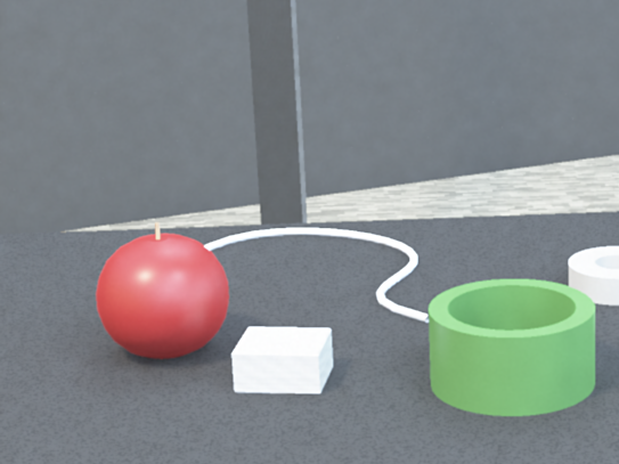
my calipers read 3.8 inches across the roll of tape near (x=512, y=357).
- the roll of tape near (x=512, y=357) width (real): 3.8 inches
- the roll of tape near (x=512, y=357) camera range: 35.6 inches
